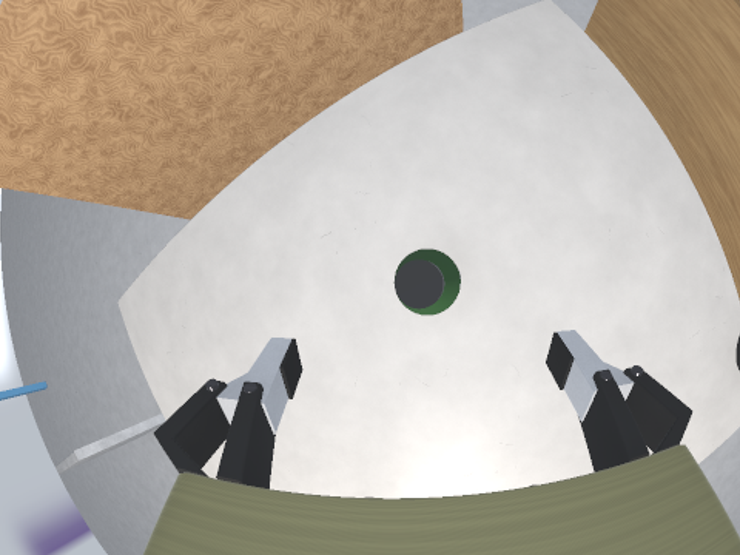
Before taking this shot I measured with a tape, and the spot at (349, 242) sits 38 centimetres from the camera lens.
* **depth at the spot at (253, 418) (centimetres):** 9
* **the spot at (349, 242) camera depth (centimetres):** 38
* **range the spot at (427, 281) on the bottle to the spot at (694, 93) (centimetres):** 54
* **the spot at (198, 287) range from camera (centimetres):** 45
